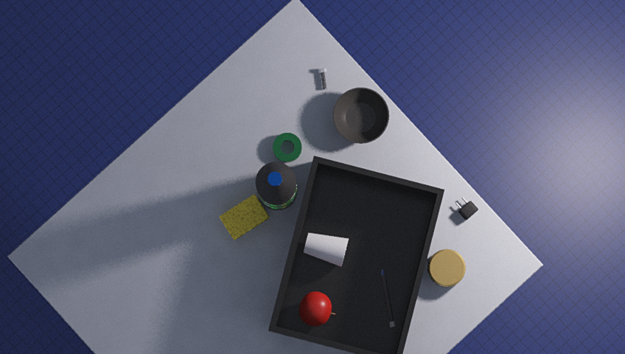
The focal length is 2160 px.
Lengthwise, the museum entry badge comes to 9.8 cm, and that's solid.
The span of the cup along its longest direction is 9 cm.
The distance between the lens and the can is 486 cm.
